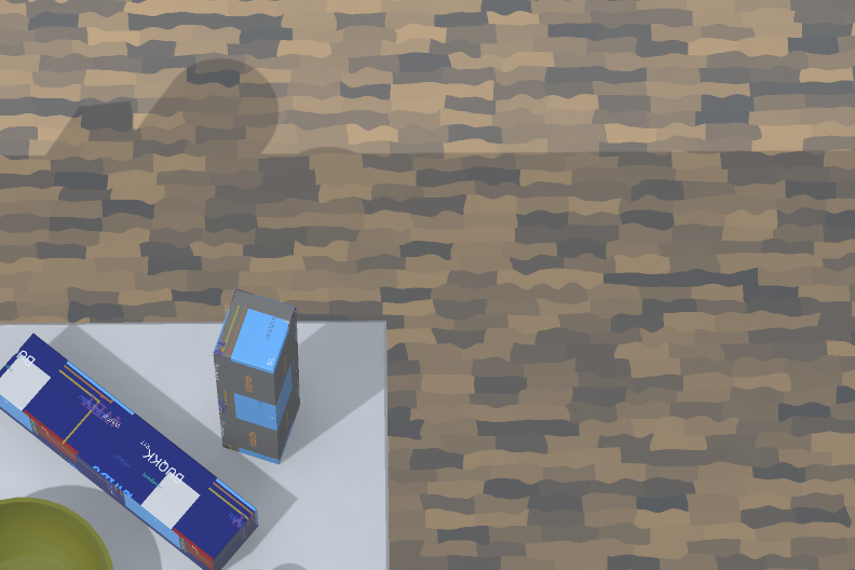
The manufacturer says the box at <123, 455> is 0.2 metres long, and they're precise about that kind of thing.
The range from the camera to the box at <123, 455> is 2.7 metres.
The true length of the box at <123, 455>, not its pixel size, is 0.2 metres.
